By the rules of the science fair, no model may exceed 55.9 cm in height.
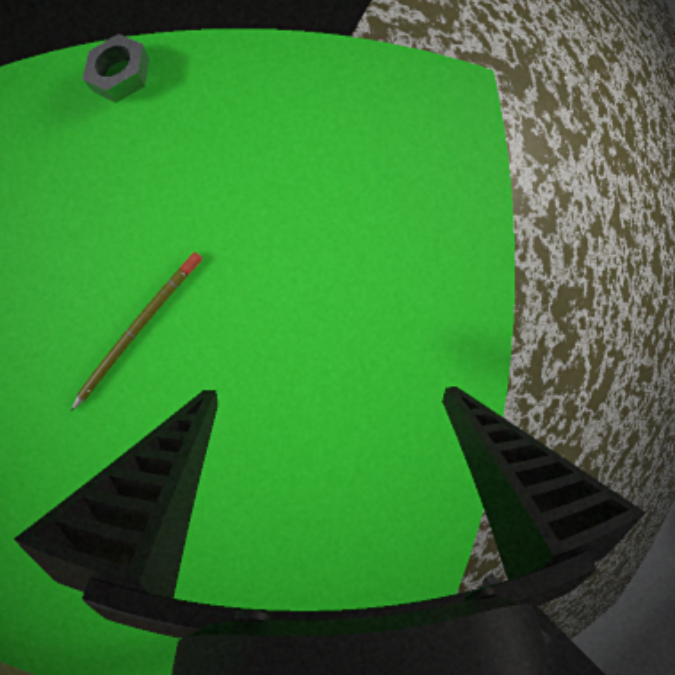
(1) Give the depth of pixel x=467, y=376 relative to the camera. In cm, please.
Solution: 26.8 cm
